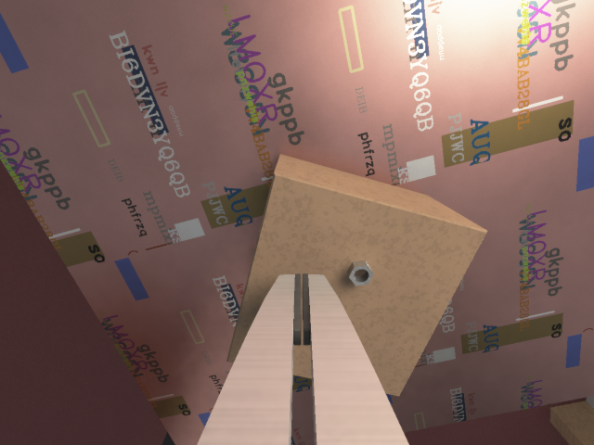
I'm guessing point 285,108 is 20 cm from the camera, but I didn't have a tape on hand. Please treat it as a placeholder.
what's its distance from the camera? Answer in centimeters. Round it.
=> 17 cm.
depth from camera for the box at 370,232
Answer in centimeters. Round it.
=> 13 cm.
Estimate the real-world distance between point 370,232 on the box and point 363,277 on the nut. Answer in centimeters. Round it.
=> 2 cm.
